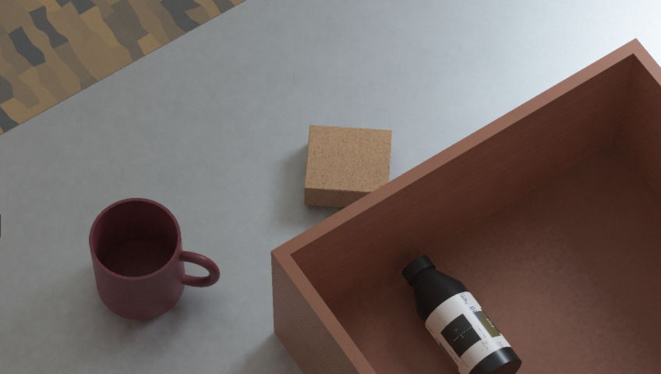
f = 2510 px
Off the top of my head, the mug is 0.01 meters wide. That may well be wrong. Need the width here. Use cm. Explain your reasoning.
Distance ≈ 233.0 cm
Edges: (96, 283), (180, 233)
Span in pixels = √((180 - 96)² + (283 - 233)²) = 98 px
Real span = distance × span in pixels / focal length = 233.0 × 98 / 2510 = 9.1 cm
